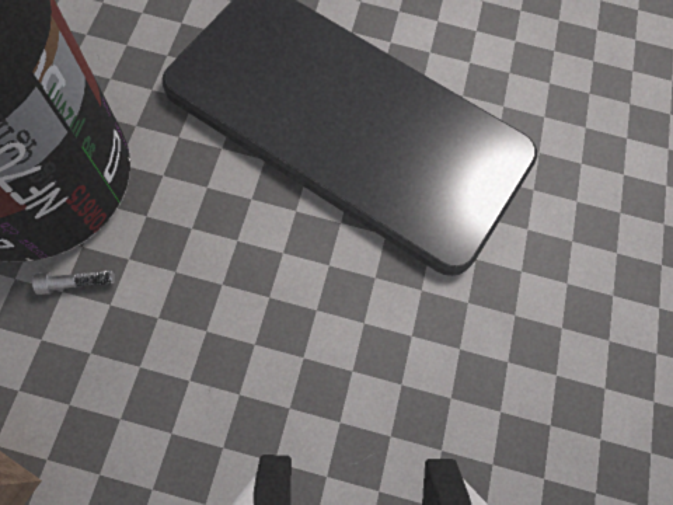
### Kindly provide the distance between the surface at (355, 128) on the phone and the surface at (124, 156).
Roughly 9.1 cm.

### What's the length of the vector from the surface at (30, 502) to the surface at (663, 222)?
Roughly 25.9 cm.

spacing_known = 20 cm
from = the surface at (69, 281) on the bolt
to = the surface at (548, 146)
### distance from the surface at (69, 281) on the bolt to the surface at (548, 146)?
20 cm.

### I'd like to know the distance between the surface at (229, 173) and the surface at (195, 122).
Roughly 2.8 cm.

